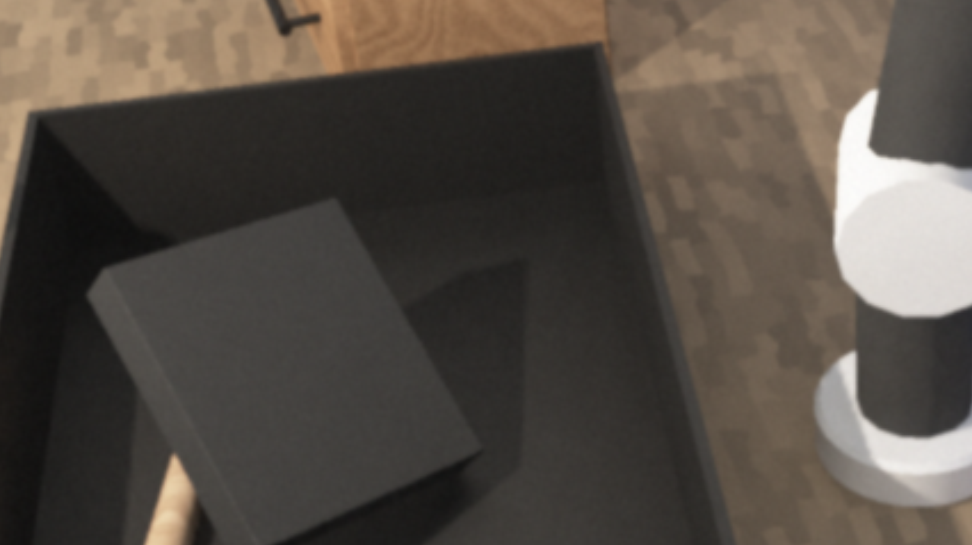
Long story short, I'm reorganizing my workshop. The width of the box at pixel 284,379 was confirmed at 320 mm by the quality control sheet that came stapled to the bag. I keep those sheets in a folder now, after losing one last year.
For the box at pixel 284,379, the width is 320 mm.
